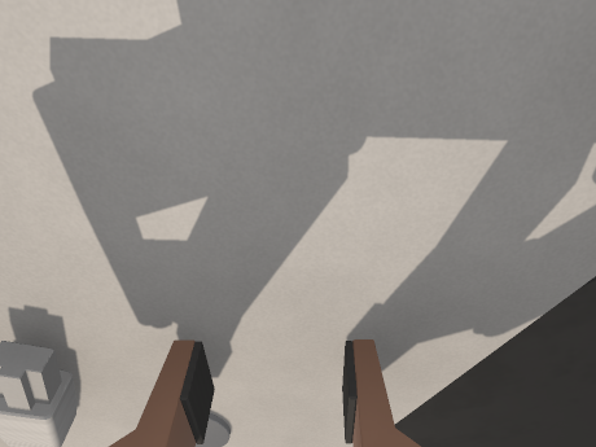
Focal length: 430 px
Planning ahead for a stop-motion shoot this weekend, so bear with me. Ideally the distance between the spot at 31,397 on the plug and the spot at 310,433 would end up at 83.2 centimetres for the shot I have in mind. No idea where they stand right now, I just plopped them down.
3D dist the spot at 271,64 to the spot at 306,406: 9.6 centimetres.
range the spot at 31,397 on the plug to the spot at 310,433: 7.7 centimetres.
